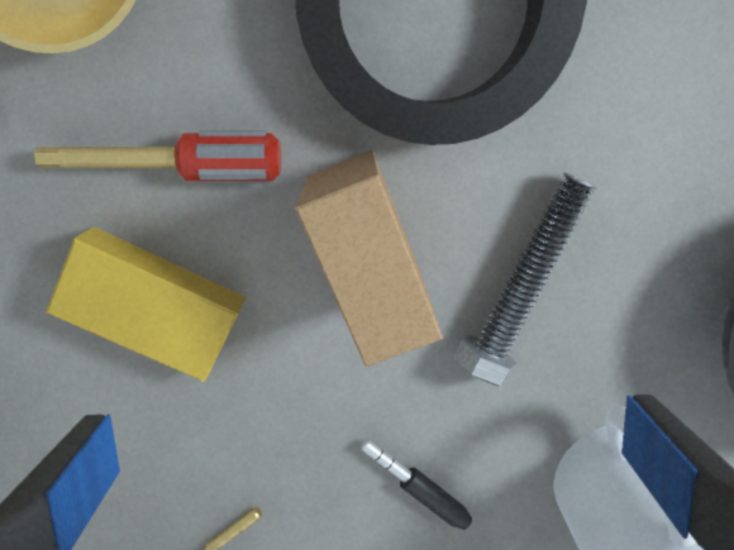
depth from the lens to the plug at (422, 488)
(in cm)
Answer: Approx. 31.1 cm.
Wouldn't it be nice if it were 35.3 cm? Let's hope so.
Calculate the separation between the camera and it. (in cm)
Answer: Approx. 31.1 cm.
